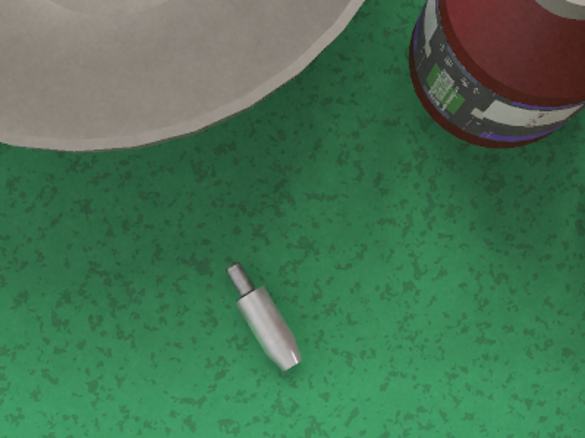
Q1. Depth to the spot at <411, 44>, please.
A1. Its depth is about 45.8 cm.

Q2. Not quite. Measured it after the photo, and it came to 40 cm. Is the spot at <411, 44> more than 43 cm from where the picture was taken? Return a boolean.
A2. False

